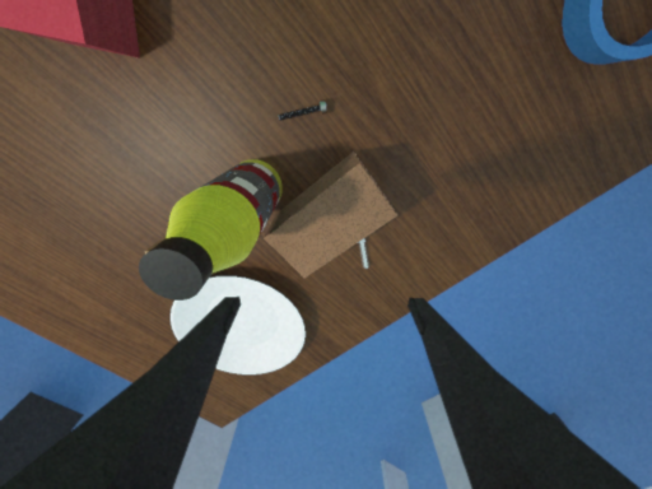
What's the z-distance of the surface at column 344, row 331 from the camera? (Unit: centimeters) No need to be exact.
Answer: 36 centimetres
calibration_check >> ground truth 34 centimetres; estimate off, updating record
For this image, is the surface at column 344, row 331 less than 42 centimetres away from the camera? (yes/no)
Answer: yes
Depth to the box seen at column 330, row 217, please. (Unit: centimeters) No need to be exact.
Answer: 20 centimetres
